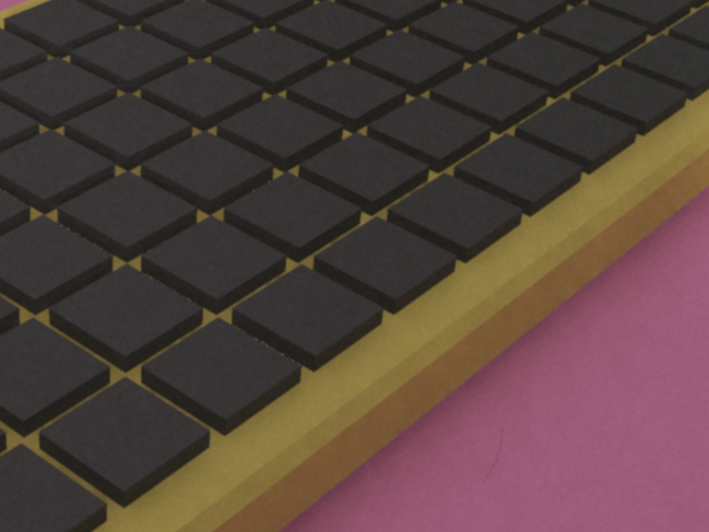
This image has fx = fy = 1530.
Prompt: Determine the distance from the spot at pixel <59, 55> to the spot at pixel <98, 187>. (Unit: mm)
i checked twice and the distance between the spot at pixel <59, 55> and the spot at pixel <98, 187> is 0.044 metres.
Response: 44mm

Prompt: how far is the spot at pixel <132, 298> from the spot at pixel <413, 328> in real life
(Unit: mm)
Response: 37mm

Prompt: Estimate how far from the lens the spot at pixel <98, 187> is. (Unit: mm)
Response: 215mm

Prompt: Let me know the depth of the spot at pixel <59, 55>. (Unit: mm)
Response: 250mm

